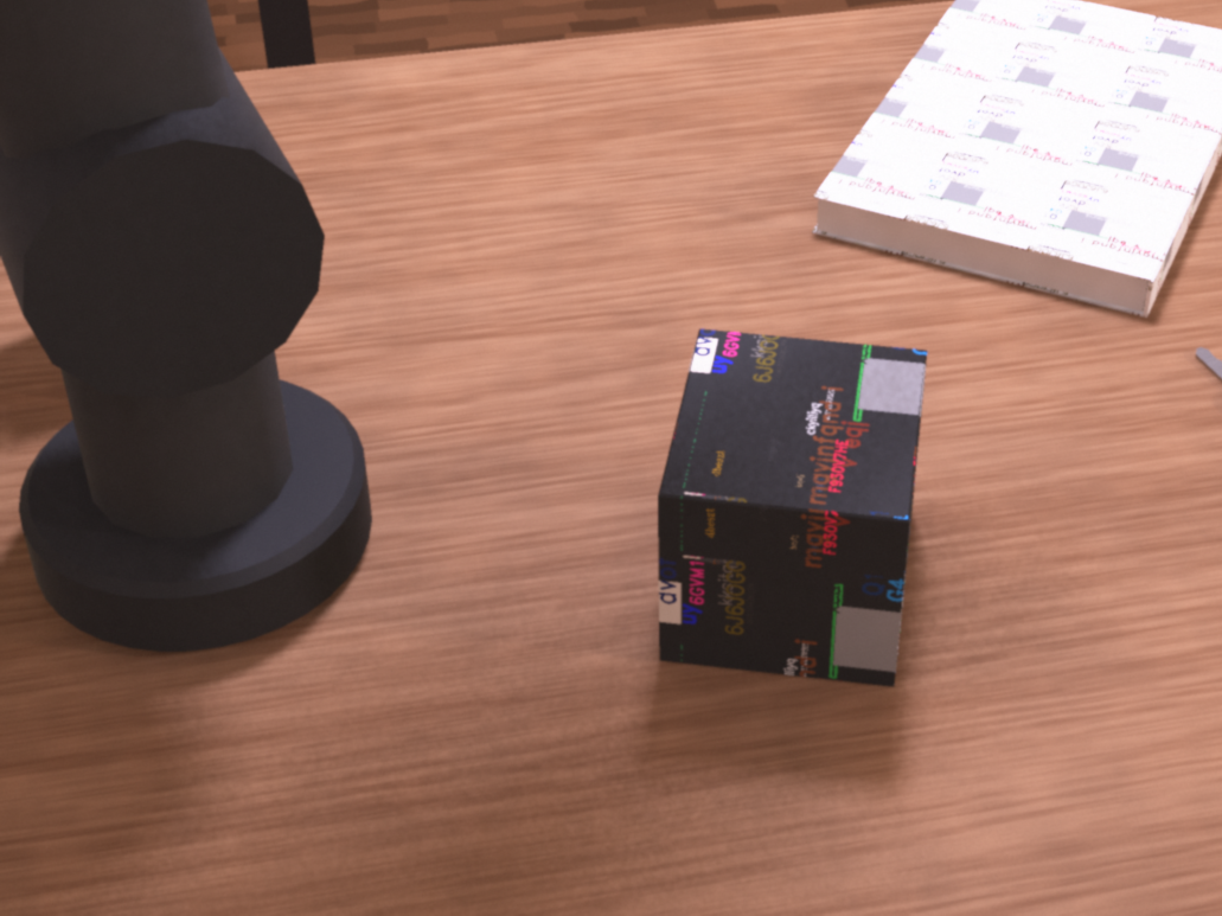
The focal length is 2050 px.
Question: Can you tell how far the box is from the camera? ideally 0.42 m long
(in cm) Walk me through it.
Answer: Physical size ~ 12.2 cm
Endpoints: (768, 672), (801, 339)
Size in the image = sqrt((801 - 768)**2 + (672 - 339)**2) = 335 px
Depth = focal length * physical size / size in the image = 2050 * 12.2 / 335 = 74.7 cm
